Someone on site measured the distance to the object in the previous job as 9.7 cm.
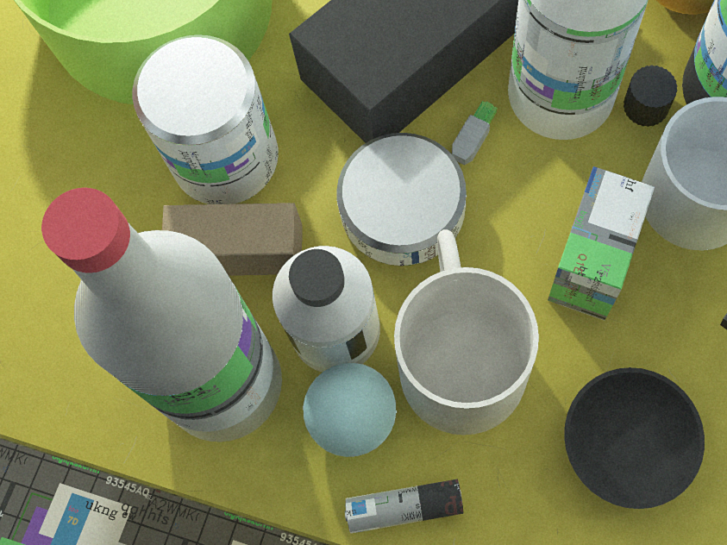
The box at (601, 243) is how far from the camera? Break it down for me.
True size ≈ 3.9 cm
Edge pixels: (570, 233), (632, 254)
Size in pixels = sqrt((632 - 570)^2 + (254 - 233)^2) = 65 px
Focal length ≈ 1110 px
Distance from the camera = focal length * true size / size in pixels = 1110 * 3.9 / 65 = 66.6 cm
